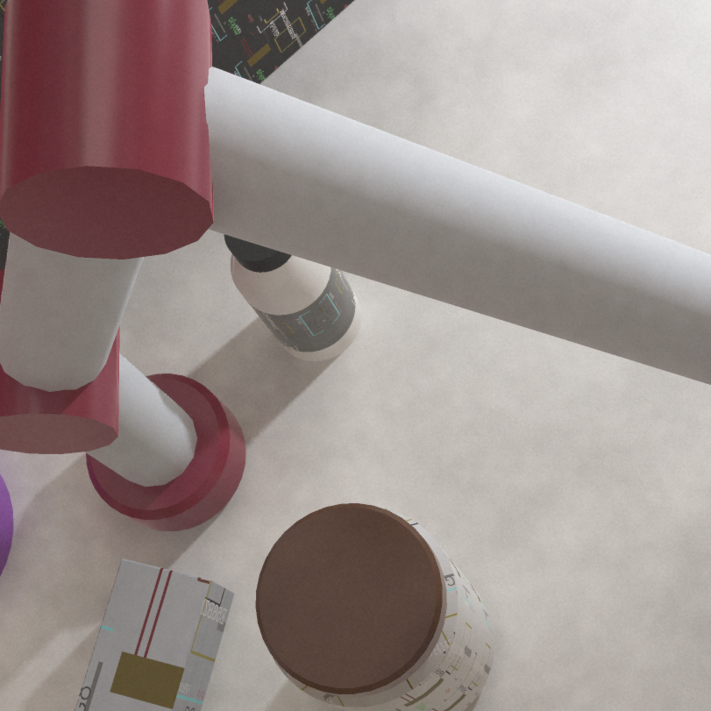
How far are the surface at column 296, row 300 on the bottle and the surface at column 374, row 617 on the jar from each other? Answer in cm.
approx. 17.6 centimeters
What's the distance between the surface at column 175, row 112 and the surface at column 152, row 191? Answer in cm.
approx. 2.1 centimeters
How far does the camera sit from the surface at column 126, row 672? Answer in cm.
approx. 63.7 centimeters
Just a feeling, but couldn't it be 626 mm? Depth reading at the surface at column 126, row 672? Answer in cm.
approx. 63.7 centimeters
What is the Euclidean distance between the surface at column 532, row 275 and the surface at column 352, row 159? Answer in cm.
approx. 7.3 centimeters
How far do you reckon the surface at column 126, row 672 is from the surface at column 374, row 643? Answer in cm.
approx. 17.3 centimeters
